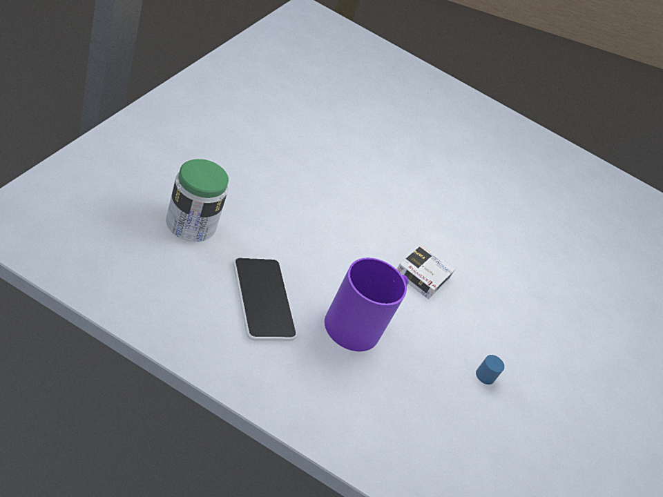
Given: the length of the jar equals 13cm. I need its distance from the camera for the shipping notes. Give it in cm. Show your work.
True size = 13.0 cm (from the question)
Edges: (187, 240), (207, 160)
Apparent size = √((207 - 187)² + (240 - 160)²) = 82 px
Focal length ≈ 770 px
Distance from the camera = focal length × true size / apparent size = 770 × 13.0 / 82 = 122.1 cm
